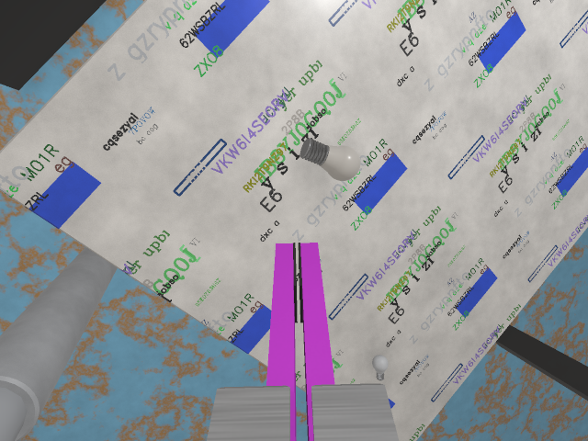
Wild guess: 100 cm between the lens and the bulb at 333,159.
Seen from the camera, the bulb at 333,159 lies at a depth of 40 cm.
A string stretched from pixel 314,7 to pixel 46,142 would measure 32 cm.
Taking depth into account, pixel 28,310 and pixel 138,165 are 31 cm apart.
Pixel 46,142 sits 34 cm from the camera.
